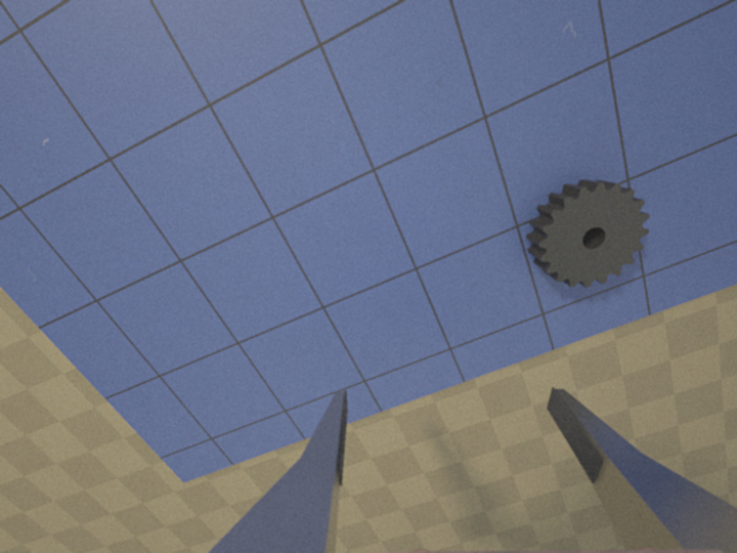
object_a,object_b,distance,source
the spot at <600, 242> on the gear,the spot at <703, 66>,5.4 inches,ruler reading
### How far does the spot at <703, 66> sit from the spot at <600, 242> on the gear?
5.4 inches

